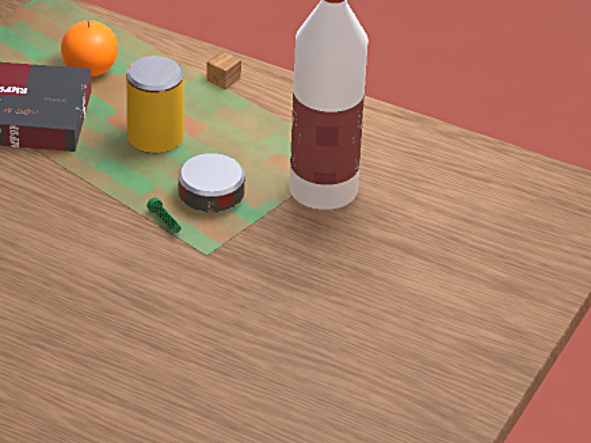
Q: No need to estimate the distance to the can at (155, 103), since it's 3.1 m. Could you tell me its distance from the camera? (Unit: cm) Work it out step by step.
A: Depth = 310.0 cm (from the question)
Answer: 310.0 cm
